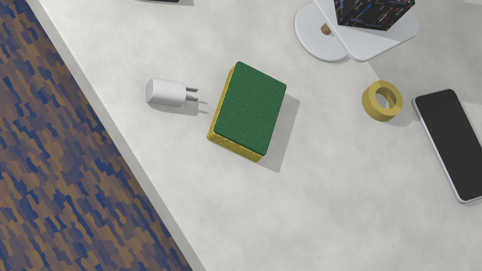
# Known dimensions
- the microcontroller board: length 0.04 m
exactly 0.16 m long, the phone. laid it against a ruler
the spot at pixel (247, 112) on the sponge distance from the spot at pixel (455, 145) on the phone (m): 0.32
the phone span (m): 0.16
